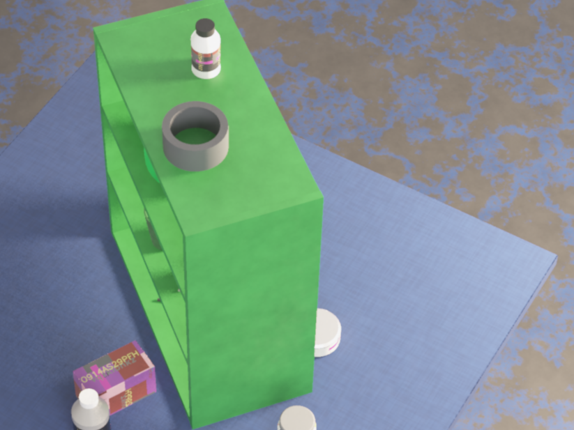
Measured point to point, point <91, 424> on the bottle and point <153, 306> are 32 centimeters apart.
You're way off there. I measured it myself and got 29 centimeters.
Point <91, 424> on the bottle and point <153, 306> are 29 centimeters apart.
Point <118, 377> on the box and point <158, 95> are 46 centimeters apart.
